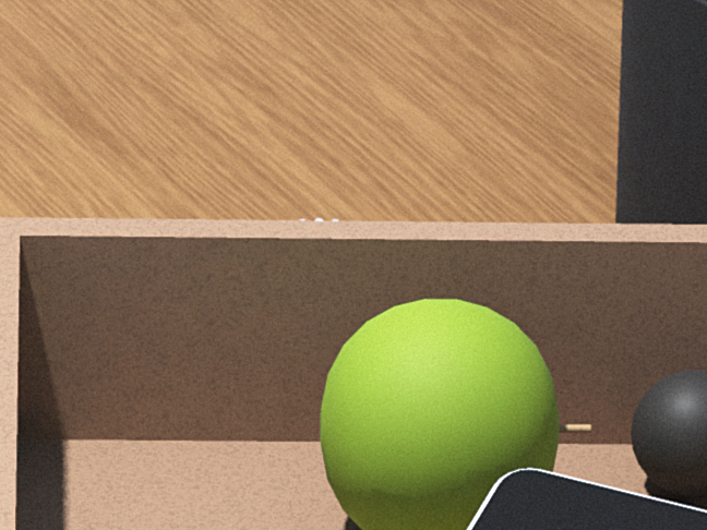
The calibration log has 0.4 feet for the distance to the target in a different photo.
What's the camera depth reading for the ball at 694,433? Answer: 5.5 feet from the camera.
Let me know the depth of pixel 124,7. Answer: About 6.8 feet.
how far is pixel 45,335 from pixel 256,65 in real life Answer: They're about 1.1 feet apart.
